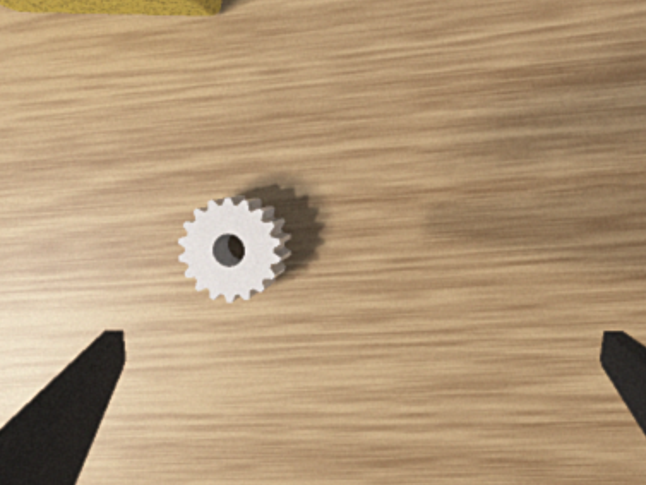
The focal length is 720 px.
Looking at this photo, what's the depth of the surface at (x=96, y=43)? 21.4 cm
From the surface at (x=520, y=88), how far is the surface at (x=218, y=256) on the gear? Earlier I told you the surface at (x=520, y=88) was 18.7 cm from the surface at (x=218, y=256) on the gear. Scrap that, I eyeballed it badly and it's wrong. 9.6 cm
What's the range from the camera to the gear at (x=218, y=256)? 20.3 cm
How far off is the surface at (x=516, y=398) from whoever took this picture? 20.7 cm
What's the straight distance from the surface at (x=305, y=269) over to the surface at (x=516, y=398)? 7.1 cm
